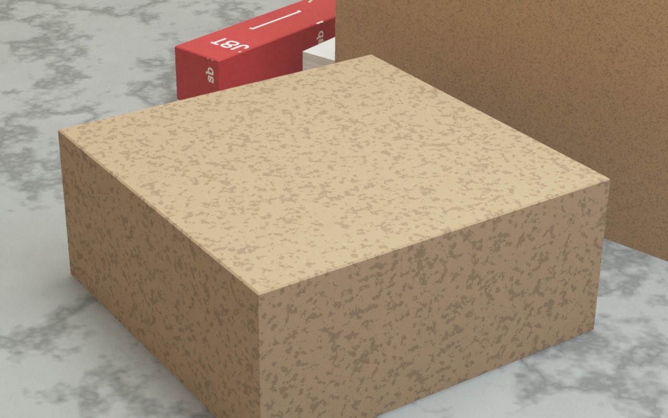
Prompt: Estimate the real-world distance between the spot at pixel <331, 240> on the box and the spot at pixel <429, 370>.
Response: 0.082 m.

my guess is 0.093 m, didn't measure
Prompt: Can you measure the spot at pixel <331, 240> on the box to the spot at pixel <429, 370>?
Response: 0.082 m.

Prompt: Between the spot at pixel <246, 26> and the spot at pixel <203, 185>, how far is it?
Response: 0.326 m.

